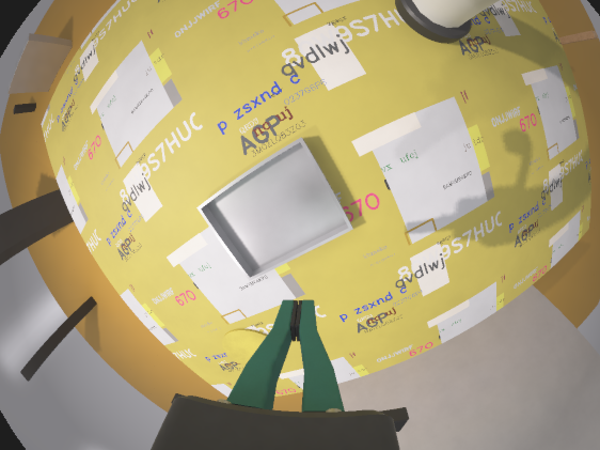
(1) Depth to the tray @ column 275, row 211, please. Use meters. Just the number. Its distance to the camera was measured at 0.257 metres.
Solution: 0.257
